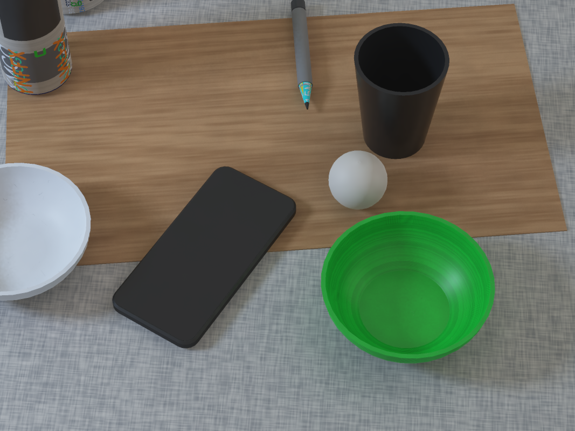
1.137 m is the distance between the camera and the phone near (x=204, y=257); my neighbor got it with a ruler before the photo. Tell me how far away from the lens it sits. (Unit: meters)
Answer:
1.137m
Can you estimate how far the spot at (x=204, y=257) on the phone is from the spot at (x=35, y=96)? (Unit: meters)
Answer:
0.22m
